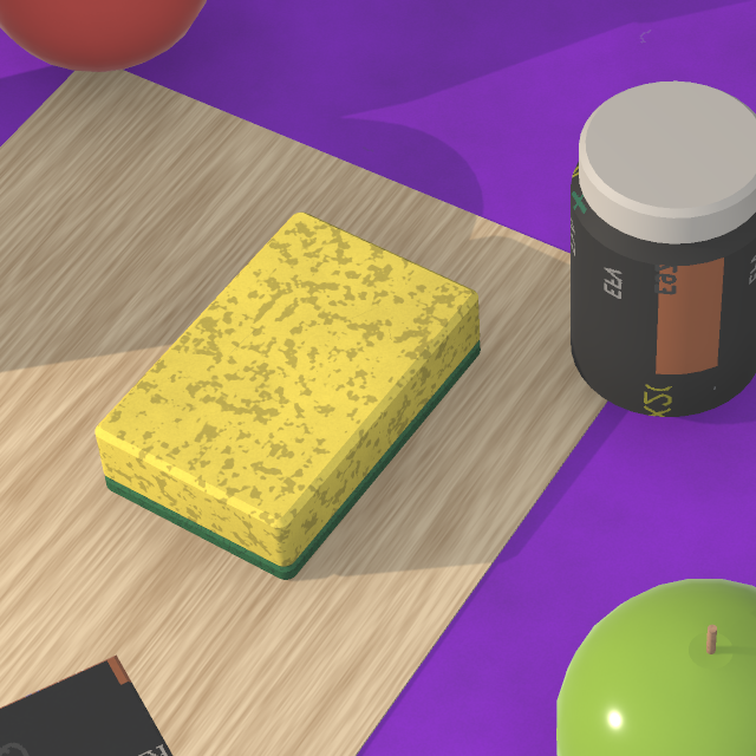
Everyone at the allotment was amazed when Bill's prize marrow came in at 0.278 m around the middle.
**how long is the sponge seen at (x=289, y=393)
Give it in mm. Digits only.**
112

